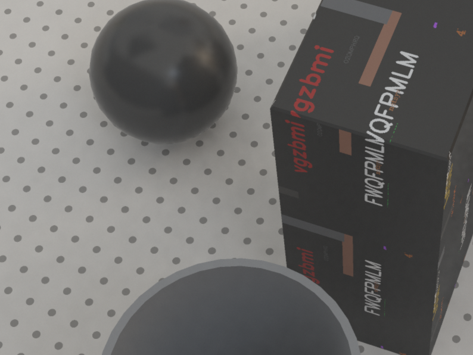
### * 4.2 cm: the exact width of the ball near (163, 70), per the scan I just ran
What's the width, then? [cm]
4.2 cm.

